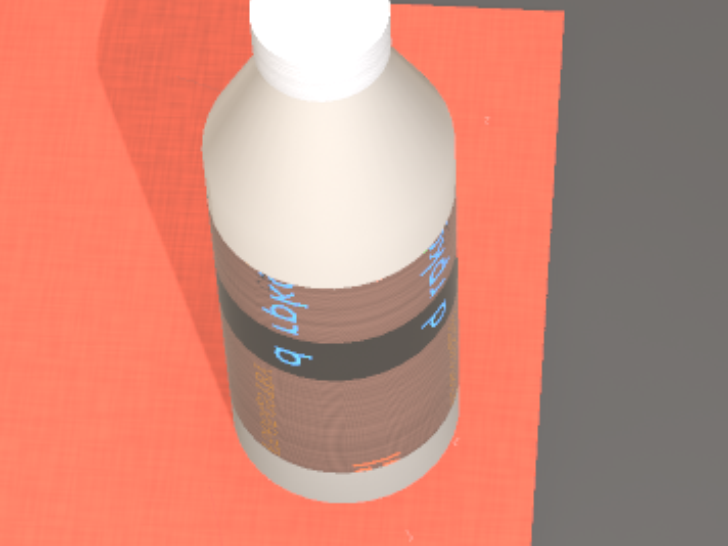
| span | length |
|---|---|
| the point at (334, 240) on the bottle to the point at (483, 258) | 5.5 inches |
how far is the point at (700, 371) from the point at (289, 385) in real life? 4.7 inches.
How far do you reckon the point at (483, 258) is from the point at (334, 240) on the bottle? 5.5 inches.
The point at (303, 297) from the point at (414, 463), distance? 3.4 inches.
